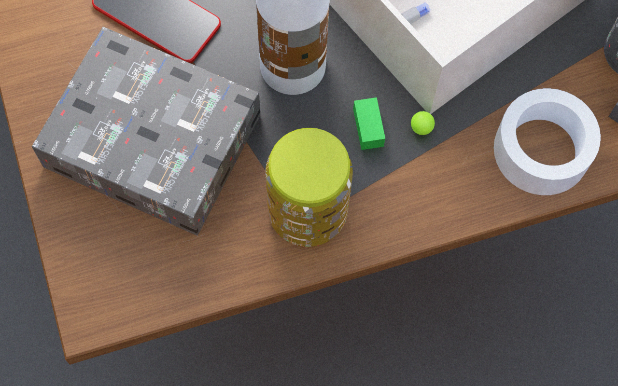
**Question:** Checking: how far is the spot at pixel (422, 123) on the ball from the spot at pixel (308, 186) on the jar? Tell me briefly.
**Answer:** It comes to 20.6 cm.

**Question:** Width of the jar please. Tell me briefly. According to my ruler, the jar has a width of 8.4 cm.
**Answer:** No need to estimate: it's 8.4 cm.

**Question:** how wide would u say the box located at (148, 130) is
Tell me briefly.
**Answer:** 20 cm wide.

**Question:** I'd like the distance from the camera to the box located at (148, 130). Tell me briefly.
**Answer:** The camera is 121.3 cm from the box located at (148, 130).

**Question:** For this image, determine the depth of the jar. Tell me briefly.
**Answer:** That's 111.2 cm.

